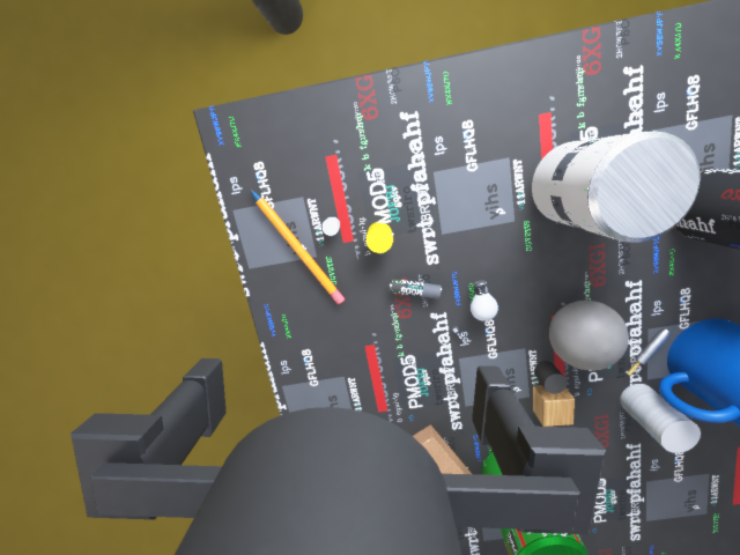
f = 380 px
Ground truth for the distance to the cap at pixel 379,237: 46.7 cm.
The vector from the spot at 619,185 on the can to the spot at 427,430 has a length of 41.3 cm.
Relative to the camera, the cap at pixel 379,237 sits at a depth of 46.7 cm.
